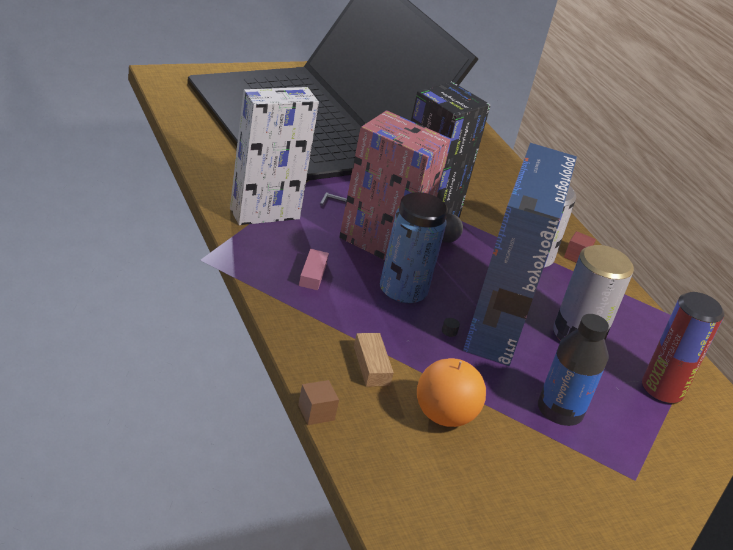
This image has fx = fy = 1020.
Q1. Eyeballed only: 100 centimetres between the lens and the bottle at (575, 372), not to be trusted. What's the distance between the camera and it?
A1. About 111 centimetres from the camera.

